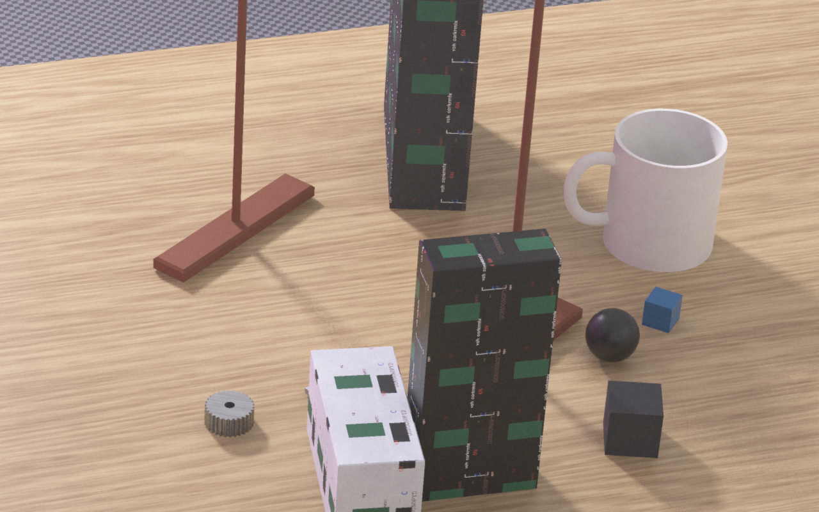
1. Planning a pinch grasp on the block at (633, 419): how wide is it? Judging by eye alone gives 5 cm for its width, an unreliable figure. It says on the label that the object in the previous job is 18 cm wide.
4 cm.
